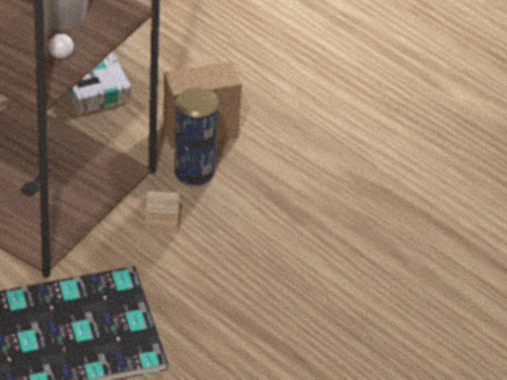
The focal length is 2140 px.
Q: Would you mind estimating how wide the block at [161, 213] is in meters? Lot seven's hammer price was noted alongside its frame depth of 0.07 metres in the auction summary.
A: Approx. 0.04 metres
